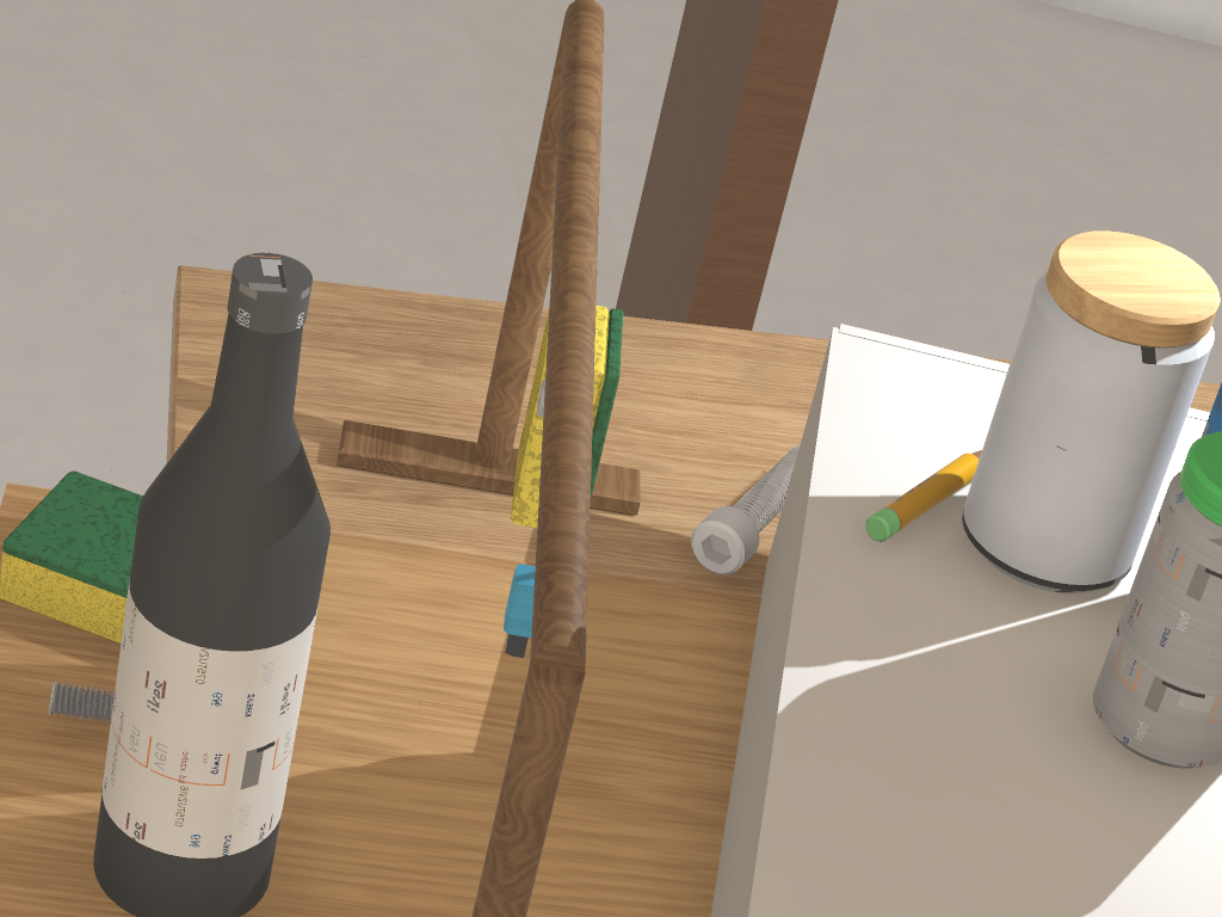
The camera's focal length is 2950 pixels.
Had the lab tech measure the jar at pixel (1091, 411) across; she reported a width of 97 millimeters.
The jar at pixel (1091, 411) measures 97 millimeters across.
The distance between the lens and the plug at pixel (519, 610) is 1363 millimeters.
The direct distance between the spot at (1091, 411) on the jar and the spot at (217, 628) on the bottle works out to 472 millimeters.
